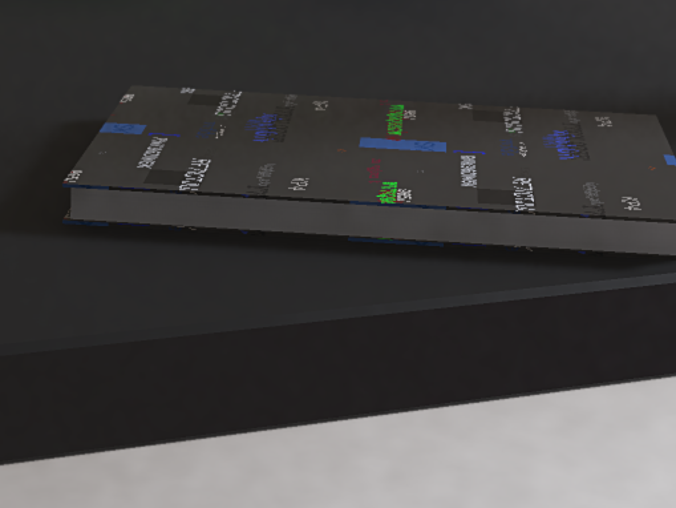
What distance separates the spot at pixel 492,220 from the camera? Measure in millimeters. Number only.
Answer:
507
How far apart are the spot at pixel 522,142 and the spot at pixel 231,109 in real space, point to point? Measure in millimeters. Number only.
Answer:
94
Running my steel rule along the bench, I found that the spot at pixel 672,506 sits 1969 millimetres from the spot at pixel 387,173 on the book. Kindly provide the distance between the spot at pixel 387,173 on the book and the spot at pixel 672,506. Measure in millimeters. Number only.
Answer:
1969
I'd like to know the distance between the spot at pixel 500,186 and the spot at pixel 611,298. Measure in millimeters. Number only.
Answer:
54
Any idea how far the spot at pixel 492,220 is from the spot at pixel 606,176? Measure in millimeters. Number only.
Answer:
51
